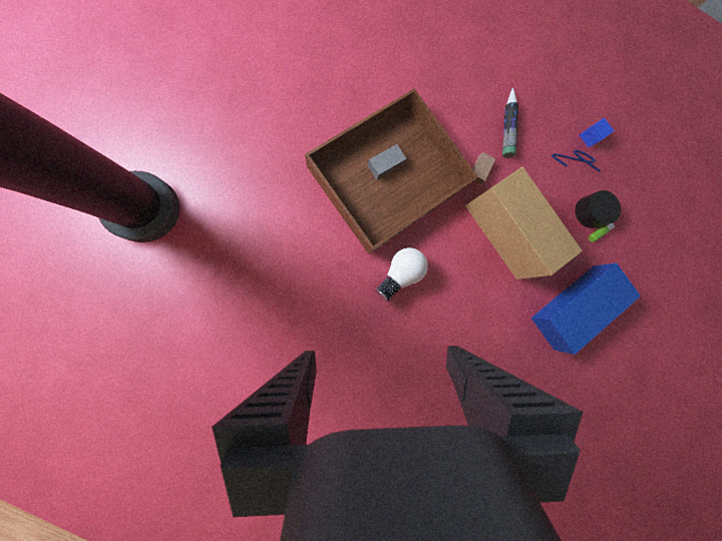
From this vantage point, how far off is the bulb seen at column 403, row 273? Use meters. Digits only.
0.375
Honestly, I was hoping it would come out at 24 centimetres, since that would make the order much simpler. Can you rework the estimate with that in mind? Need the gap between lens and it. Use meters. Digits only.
0.375
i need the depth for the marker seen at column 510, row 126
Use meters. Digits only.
0.444
